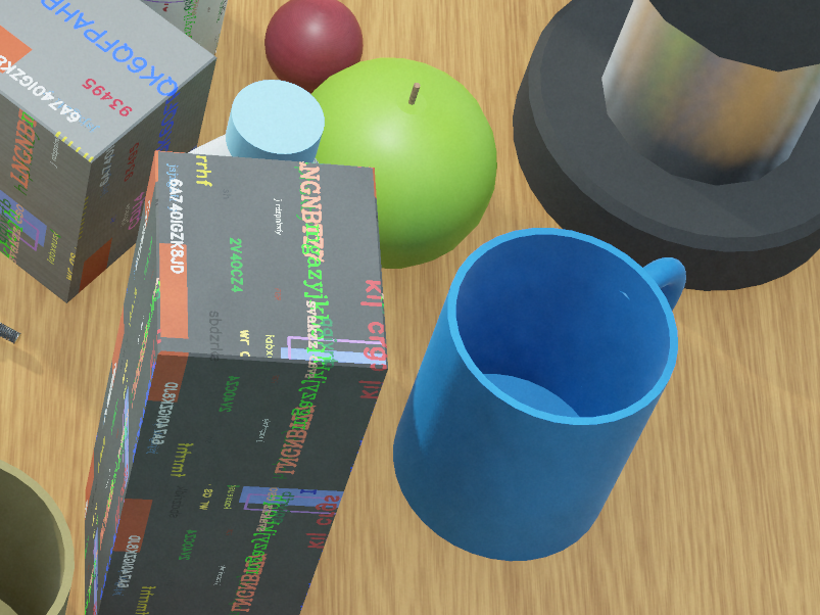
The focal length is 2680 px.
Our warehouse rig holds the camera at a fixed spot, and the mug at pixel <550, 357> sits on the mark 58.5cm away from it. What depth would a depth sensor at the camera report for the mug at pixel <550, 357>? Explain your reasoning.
Distance ≈ 58.5 cm, as given
No estimate is needed, so the answer is 58.5 cm.
